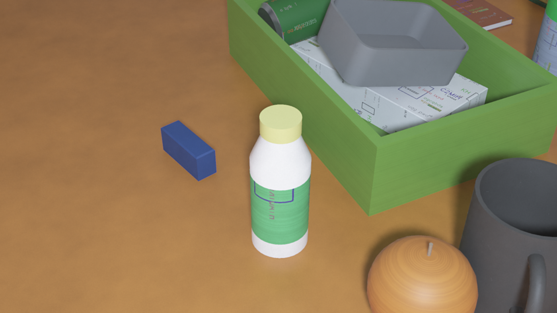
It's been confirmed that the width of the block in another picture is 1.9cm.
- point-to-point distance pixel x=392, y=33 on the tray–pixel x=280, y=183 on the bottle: 27.6cm.
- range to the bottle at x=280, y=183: 48.1cm.
